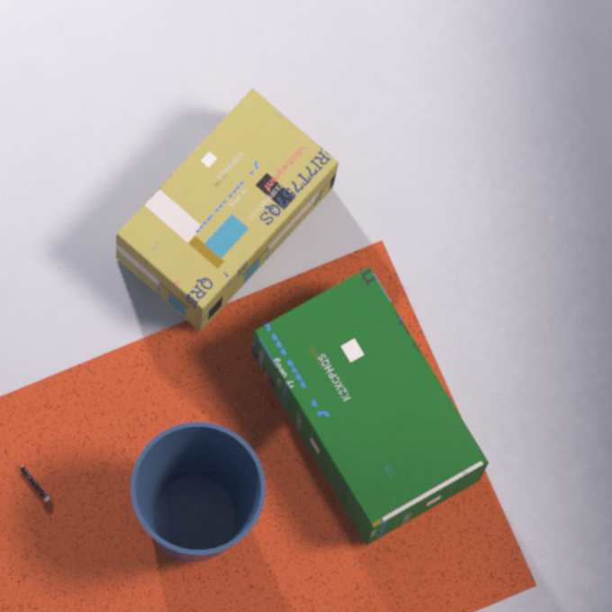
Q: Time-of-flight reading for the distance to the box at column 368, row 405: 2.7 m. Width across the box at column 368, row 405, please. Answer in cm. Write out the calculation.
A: Distance from the camera ≈ 270.0 cm (as stated)
Opposite edges: (305, 442), (431, 367)
Span in pixels = √((431 - 305)² + (442 - 367)²) = 147 px
Focal length ≈ 4050 px
Physical span = distance from the camera × span in pixels / focal length = 270.0 × 147 / 4050 = 9.8 cm
